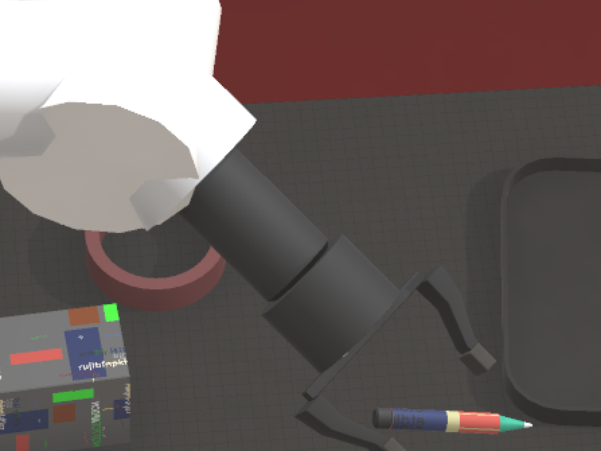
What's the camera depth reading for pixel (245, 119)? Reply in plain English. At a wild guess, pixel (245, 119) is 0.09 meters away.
Somewhere near 2.07 meters.
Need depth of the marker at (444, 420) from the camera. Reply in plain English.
The marker at (444, 420) sits about 2.1 meters away.
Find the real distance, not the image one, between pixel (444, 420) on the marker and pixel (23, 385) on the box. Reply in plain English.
Around 0.43 meters, point to point.
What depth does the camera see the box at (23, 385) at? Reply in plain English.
2.45 meters.
